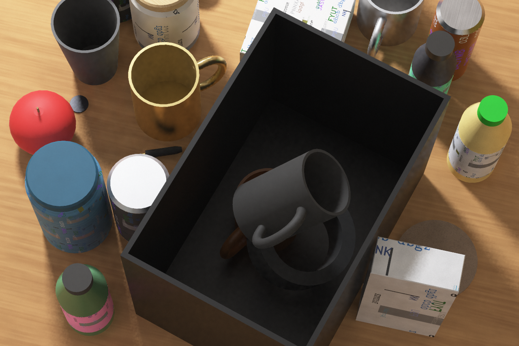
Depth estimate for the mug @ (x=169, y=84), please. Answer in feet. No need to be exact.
5 ft

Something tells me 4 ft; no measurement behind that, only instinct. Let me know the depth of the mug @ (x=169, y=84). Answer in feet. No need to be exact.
5 ft

